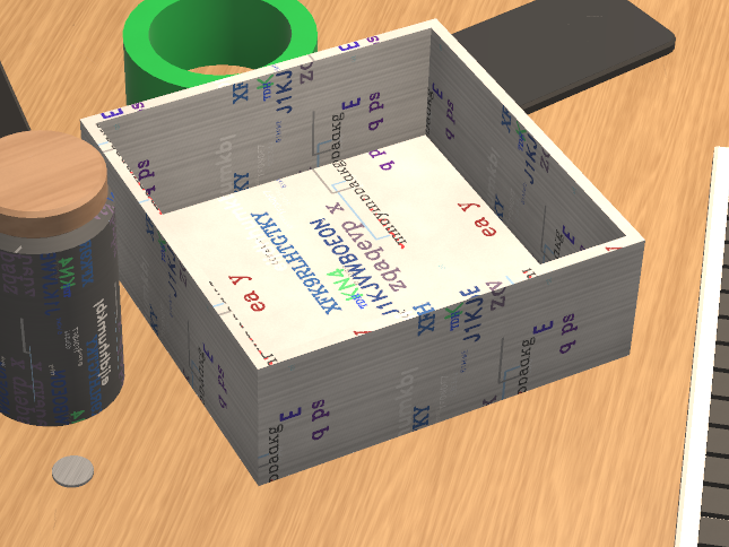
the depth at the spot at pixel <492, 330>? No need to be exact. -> 107 cm
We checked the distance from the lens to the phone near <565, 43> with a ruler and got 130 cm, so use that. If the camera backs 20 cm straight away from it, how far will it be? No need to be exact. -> 150 cm
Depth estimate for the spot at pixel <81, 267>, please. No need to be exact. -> 101 cm
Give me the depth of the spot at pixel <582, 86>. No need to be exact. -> 128 cm
